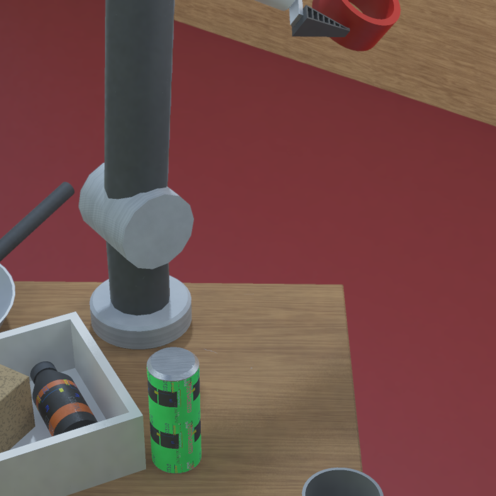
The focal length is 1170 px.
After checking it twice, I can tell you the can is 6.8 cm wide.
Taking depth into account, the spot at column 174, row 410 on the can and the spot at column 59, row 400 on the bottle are 19.4 cm apart.
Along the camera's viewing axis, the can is 156.1 cm out.
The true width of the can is 6.8 cm.
